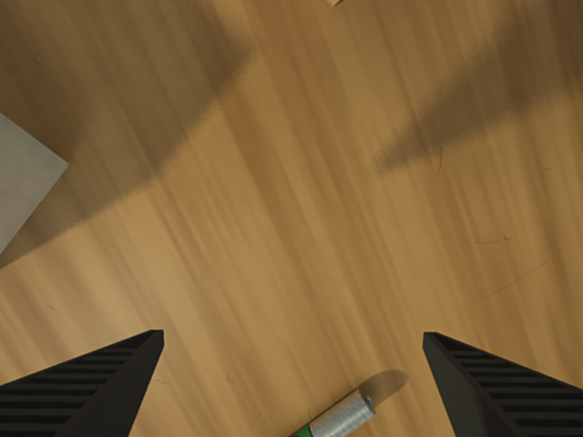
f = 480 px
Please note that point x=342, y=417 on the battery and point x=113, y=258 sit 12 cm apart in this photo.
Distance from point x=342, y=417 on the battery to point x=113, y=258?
12 cm

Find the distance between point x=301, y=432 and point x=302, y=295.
6.4 cm

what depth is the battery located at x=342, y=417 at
21.3 cm

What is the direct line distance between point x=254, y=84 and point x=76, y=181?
8 cm

